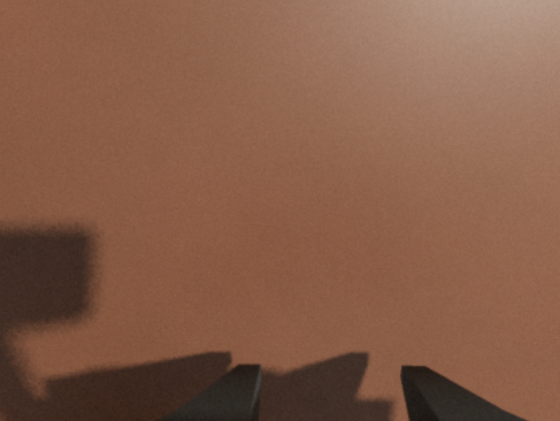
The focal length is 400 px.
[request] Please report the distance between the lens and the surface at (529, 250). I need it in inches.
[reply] 4.5 inches
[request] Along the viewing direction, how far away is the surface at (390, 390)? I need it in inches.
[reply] 5.2 inches
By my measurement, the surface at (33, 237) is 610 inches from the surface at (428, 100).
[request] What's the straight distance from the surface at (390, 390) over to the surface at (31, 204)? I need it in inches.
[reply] 4.9 inches
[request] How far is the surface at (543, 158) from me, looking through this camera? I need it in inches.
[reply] 4.1 inches
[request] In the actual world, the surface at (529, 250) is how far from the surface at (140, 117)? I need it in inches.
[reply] 4.4 inches
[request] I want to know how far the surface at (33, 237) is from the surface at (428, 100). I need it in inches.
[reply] It looks closer to 4.5 inches, so I'd double-check that 610 inches.
